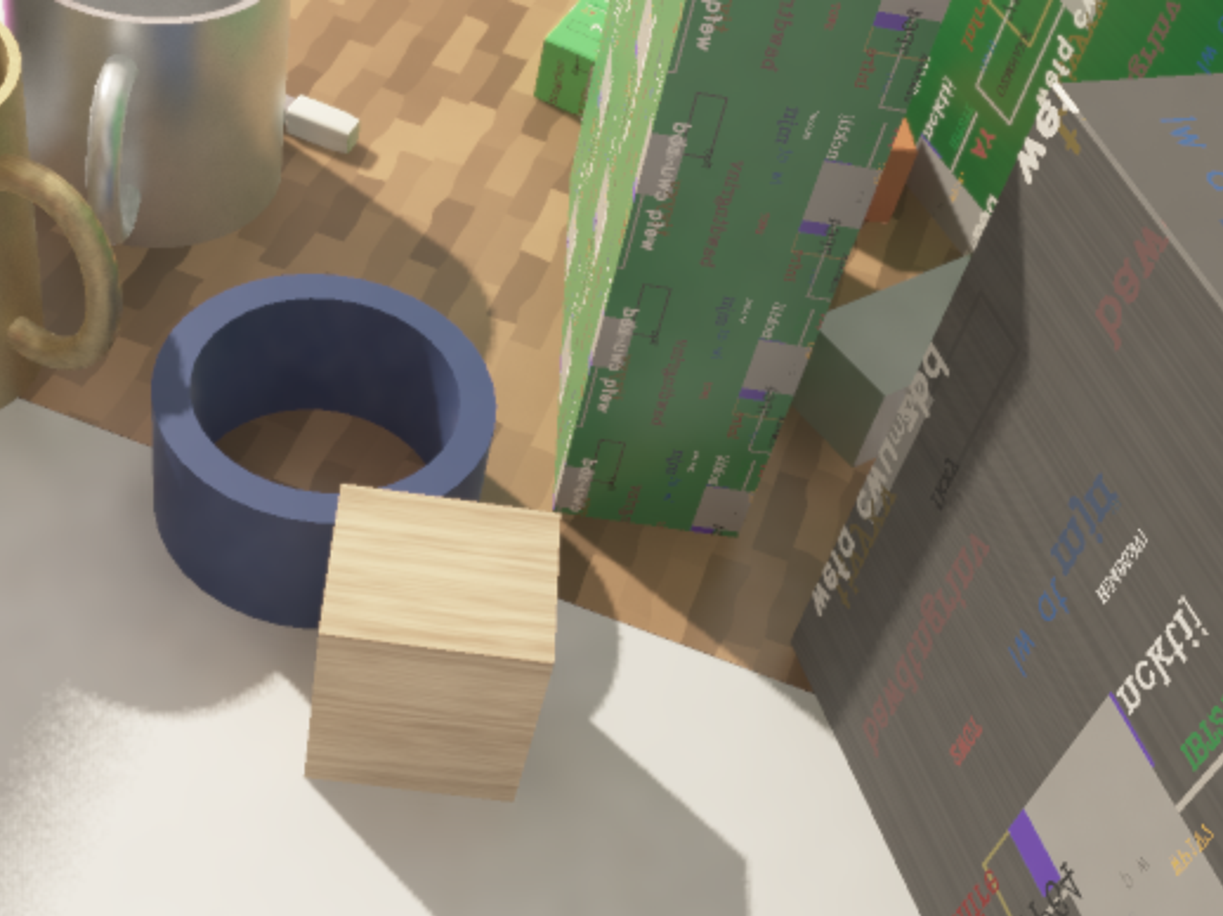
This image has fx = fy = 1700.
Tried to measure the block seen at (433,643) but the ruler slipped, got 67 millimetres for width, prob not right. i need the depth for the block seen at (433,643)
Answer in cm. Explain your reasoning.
Physical size ≈ 5.7 cm
Edge pixels: (319, 630), (553, 659)
Size in the image = √((553 − 319)² + (659 − 630)²) = 236 px
Distance = focal length × physical size / size in the image = 1700 × 5.7 / 236 = 41.1 cm
